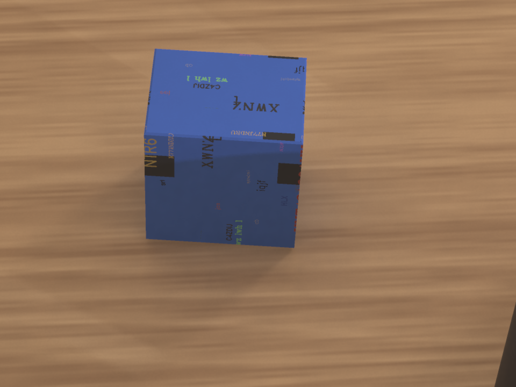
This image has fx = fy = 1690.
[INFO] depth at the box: 67 cm
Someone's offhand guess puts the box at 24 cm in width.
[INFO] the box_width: 6 cm
